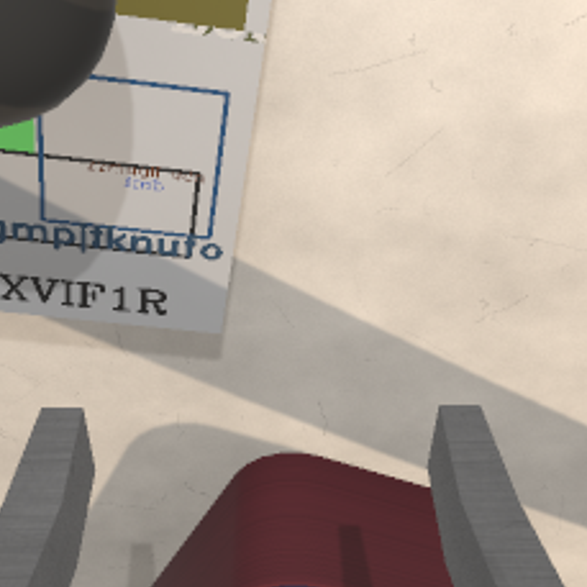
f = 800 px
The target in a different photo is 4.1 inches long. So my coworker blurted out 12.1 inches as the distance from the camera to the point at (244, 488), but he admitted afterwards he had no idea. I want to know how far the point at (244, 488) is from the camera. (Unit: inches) ~13.6 inches
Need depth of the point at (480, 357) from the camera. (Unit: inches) ~12.1 inches
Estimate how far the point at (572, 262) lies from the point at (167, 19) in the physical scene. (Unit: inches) ~6.4 inches
